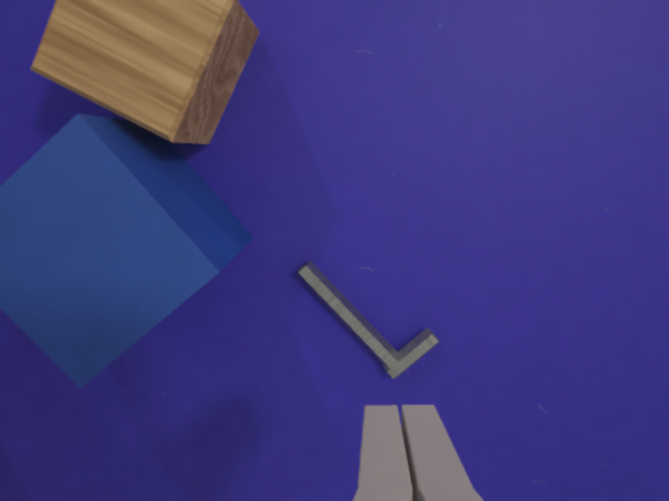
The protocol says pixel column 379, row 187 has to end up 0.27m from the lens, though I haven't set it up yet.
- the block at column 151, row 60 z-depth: 0.146m
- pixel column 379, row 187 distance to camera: 0.199m
